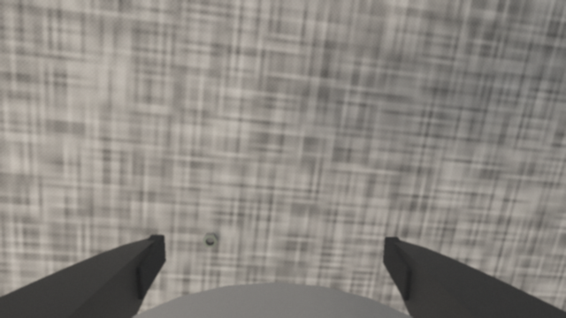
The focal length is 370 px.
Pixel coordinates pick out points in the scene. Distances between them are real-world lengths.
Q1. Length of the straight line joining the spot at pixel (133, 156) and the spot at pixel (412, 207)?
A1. roughly 21.2 cm

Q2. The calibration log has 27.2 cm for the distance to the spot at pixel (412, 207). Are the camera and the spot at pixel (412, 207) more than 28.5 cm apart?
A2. No

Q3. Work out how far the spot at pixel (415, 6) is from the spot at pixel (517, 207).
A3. 16.8 cm

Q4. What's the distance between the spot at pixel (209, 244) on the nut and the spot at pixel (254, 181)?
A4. I get 5.4 cm.

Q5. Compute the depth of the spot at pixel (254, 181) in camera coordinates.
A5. That's 25.5 cm.

